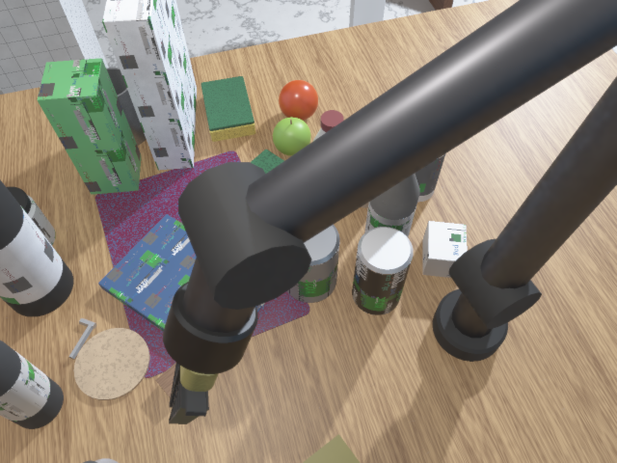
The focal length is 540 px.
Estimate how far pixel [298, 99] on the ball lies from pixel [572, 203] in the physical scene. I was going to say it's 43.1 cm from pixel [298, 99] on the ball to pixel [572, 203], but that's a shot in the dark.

approx. 51.1 cm

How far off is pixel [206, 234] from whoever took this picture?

approx. 34 cm

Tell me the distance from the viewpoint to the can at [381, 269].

approx. 62.1 cm

